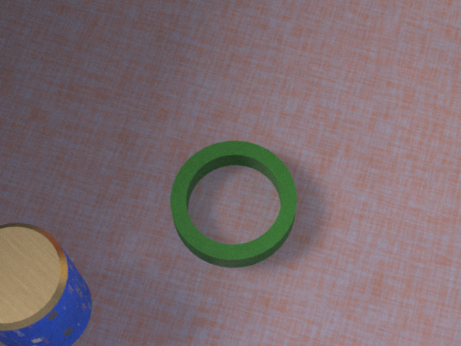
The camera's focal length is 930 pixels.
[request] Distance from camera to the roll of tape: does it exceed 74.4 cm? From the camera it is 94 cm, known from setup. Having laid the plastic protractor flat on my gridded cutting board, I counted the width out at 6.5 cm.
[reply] Yes.
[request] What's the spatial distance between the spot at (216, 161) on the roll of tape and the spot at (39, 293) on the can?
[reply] ~23.8 cm.
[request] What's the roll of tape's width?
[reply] ~12.2 cm.
